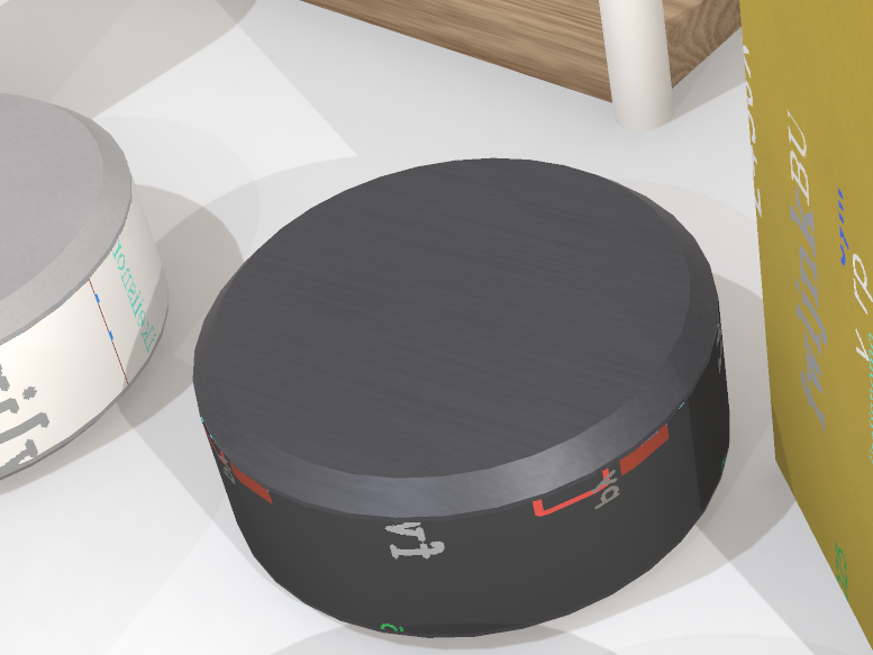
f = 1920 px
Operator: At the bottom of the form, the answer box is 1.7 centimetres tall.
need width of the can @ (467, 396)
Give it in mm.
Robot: about 81 mm
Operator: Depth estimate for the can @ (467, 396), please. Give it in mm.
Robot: about 289 mm
